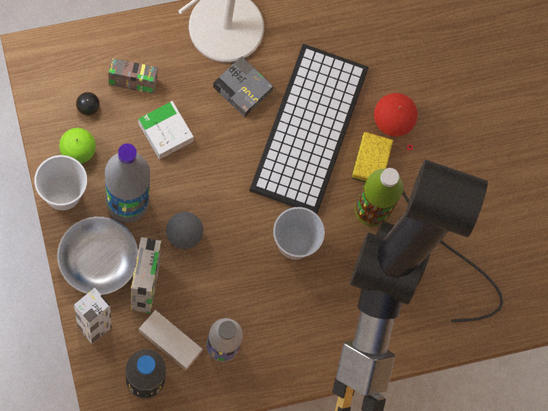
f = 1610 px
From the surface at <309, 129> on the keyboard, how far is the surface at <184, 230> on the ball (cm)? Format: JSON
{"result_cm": 31}
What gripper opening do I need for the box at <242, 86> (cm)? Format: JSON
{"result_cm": 8}
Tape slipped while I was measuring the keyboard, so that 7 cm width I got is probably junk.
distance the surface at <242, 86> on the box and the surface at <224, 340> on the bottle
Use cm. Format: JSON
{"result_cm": 50}
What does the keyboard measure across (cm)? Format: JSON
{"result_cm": 13}
